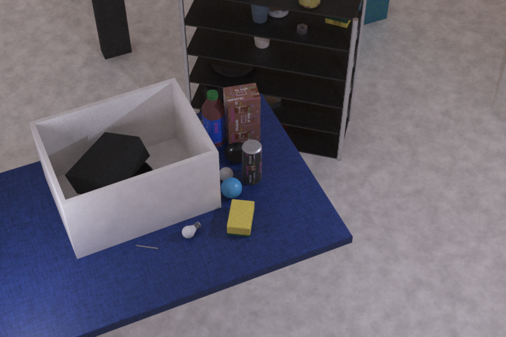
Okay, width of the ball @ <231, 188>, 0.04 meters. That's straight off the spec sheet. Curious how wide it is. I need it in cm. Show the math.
Actual size ≈ 4.0 cm (your figure)
Answer: 4.0 cm
